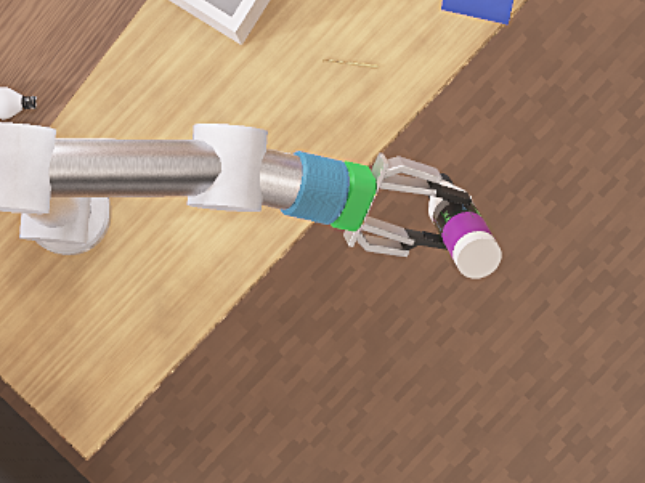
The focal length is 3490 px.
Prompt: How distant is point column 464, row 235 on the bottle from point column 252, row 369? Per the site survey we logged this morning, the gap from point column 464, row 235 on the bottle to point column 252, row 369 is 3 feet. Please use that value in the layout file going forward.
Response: 3 feet

